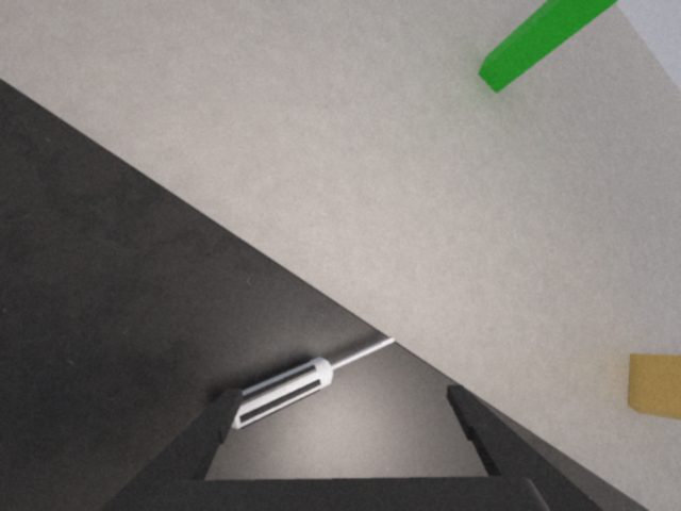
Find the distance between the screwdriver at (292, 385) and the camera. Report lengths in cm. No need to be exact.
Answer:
17
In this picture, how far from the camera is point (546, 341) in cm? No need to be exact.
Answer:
146
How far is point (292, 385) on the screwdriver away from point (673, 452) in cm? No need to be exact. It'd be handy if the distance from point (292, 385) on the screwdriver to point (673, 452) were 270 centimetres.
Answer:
259
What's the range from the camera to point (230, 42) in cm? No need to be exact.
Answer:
107
